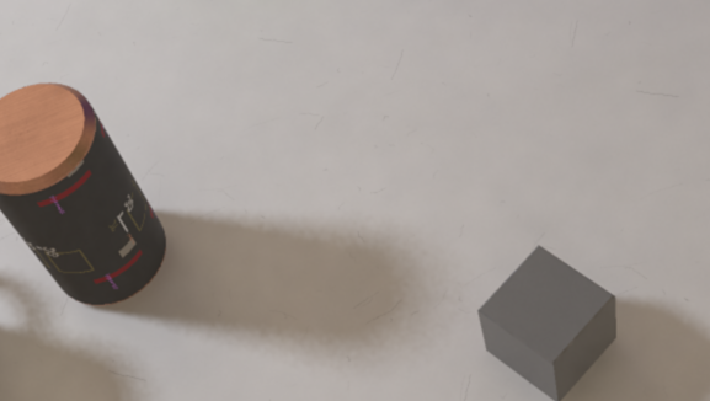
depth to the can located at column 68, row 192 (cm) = 60
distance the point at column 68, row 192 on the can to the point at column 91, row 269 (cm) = 7
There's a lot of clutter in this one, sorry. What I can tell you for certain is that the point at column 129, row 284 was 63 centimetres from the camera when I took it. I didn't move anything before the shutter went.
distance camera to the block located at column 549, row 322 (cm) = 55
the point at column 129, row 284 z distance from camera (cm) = 63
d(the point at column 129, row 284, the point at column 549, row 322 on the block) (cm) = 21
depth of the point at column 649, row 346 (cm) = 58
